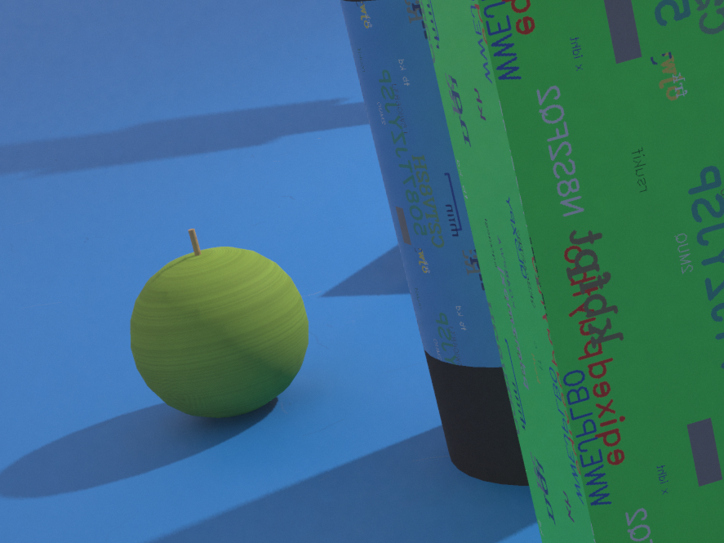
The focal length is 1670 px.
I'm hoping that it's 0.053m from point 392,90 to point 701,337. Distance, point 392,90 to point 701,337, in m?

0.184

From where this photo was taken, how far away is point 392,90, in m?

0.493

